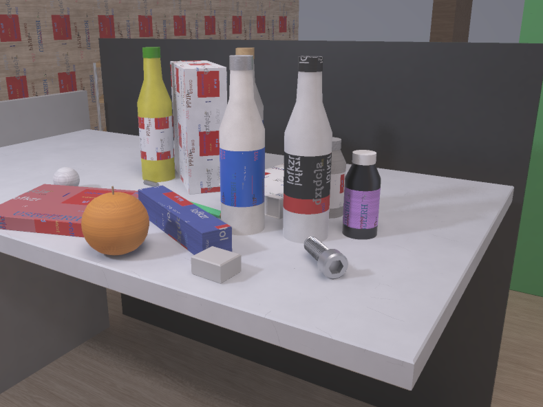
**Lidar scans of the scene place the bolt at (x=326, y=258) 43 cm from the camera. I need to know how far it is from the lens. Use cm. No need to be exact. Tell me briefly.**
Relative to the camera, the bolt at (x=326, y=258) sits at a depth of 43 cm.

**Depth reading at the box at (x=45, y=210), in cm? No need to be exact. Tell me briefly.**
In camera coordinates, the box at (x=45, y=210) has a depth of 55 cm.

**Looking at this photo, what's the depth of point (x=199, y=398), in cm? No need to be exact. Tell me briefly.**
Measured from the camera, point (x=199, y=398) is 97 cm away.

